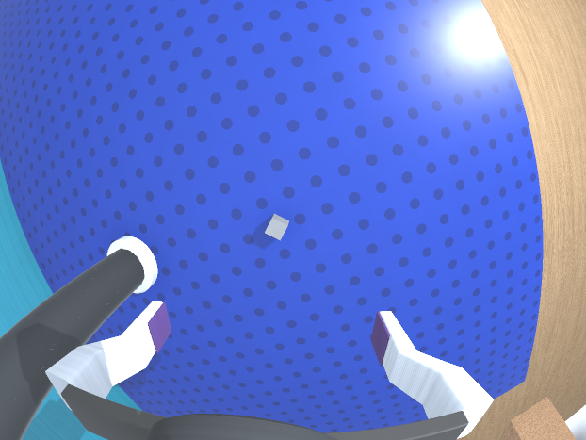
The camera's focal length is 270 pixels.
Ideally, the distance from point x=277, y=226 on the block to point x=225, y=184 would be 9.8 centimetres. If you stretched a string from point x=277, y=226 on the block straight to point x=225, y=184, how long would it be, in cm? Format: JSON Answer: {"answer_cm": 8.5}
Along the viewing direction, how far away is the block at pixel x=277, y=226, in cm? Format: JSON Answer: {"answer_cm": 31.7}
